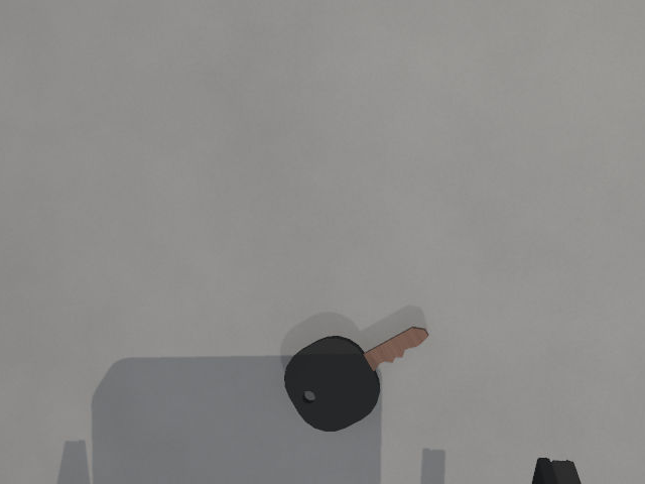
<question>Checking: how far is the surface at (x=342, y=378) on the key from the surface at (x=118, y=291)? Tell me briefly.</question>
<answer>Around 3.1 inches, point to point.</answer>
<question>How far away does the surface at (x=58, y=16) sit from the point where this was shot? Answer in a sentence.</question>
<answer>I'd estimate 9.6 inches.</answer>
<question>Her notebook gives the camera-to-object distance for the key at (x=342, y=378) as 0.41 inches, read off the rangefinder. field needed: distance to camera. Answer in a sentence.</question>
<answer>Roughly 9.3 inches. The 0.41 inches figure must have the wrong number or unit.</answer>
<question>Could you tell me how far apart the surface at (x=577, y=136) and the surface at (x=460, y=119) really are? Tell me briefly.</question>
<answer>About 1.3 inches.</answer>
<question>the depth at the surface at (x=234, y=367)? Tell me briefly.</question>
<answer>Somewhere near 9.7 inches.</answer>
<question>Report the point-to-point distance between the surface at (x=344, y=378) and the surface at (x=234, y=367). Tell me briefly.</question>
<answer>Roughly 1.4 inches.</answer>
